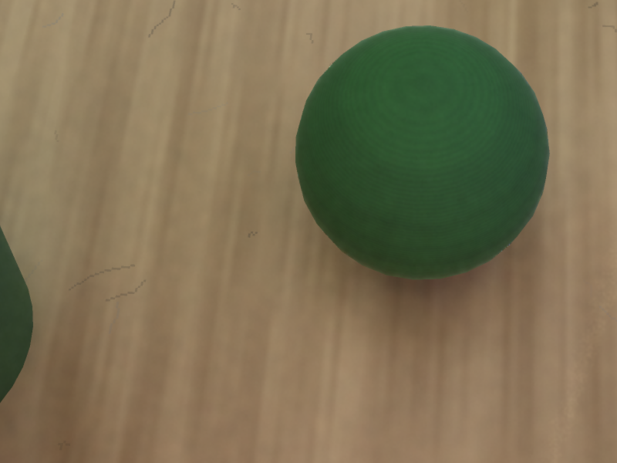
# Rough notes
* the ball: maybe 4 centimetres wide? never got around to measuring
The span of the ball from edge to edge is 5 centimetres.
